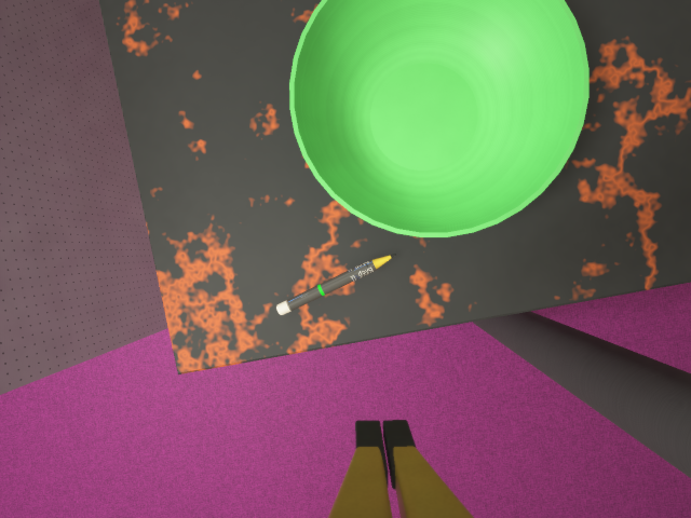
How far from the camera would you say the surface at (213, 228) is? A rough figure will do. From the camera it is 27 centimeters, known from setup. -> 27 centimeters
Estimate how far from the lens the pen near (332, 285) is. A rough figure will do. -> 26 centimeters
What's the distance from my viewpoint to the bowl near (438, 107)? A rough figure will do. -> 25 centimeters
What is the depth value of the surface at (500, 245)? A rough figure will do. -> 25 centimeters
